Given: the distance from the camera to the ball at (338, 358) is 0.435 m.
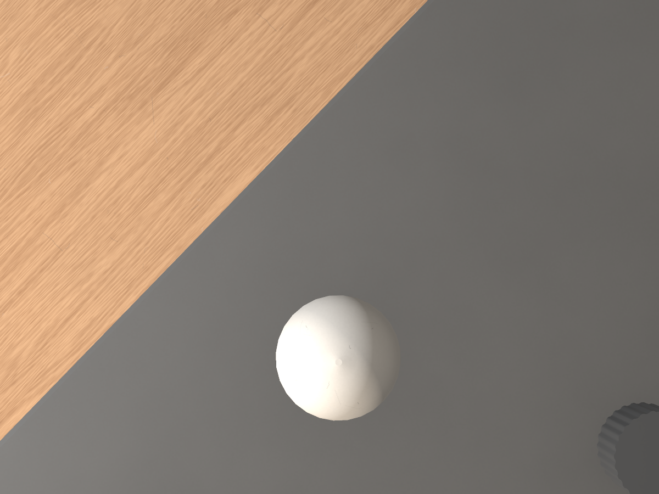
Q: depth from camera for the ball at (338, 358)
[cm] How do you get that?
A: Depth = 43.5 cm (from the question)
No estimate is needed, so the answer is 43.5 cm.
